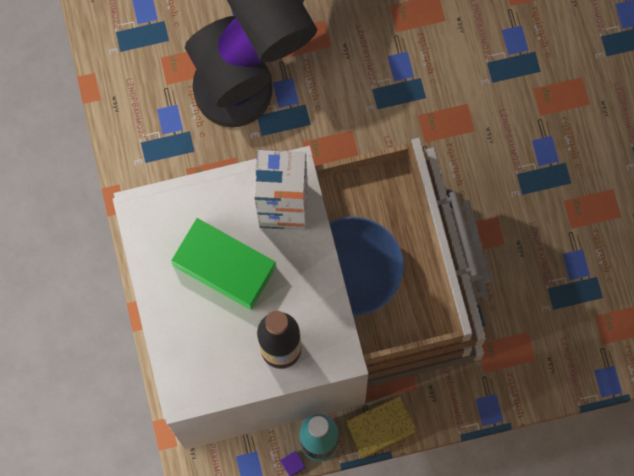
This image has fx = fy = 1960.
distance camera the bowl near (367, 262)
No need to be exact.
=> about 10 feet
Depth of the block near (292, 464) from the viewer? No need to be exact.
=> about 10 feet
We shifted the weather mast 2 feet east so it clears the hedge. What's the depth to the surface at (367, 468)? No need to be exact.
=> about 13 feet
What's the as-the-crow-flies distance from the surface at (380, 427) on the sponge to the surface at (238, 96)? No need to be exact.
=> about 2 feet
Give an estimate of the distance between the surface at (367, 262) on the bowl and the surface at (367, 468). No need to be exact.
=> about 3 feet
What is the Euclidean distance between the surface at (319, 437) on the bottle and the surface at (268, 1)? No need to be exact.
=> about 2 feet
